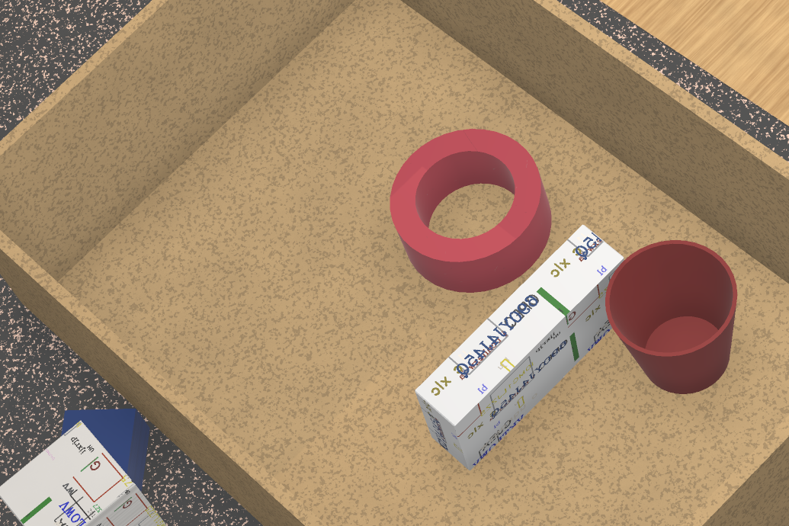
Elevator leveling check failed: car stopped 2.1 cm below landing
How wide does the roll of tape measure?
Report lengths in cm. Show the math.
Depth: about 182.6 cm
Opposite edges: (402, 241), (541, 180)
Span in pixels = sqrt((541 - 402)^2 + (241 - 180)^2) = 152 px
Focal length: about 2450 px
True span = depth * span in pixels / focal length = 182.6 * 152 / 2450 = 11.3 cm
